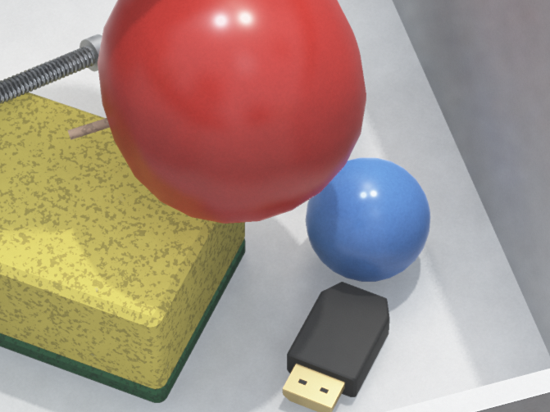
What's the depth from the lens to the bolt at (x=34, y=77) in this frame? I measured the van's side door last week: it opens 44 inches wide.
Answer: about 24.2 inches
